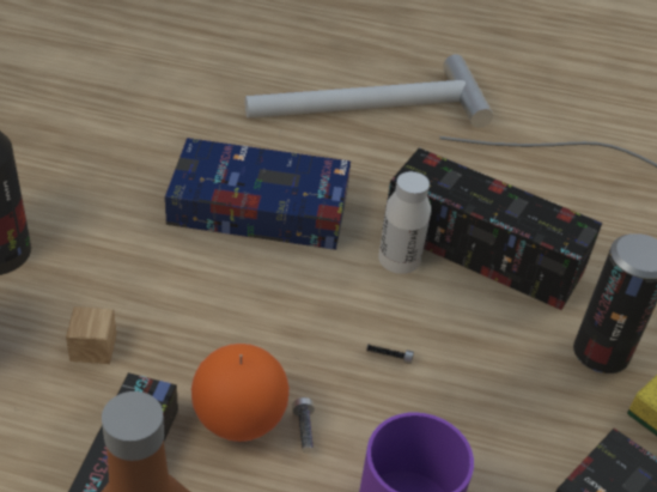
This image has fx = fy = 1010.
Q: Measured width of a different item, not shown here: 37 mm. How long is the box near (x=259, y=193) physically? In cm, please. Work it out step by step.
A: Distance ≈ 101.4 cm
Opposite edges: (171, 180), (343, 205)
Size in pixels = sqrt((343 - 171)^2 + (205 - 180)^2) = 174 px
Actual size = distance * size in pixels / focal length = 101.4 * 174 / 1010 = 17.5 cm
